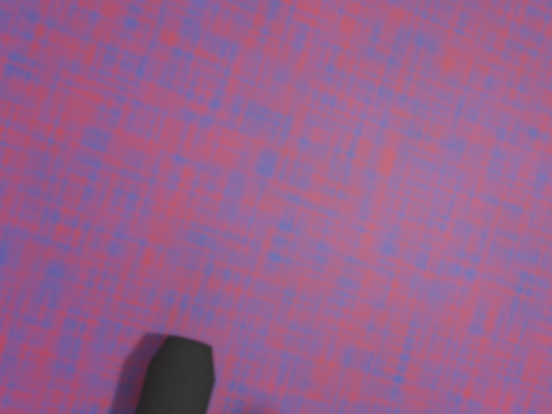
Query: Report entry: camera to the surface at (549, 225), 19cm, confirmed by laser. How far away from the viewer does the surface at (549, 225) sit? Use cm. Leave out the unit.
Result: 19
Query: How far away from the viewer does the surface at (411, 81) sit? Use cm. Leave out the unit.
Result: 18
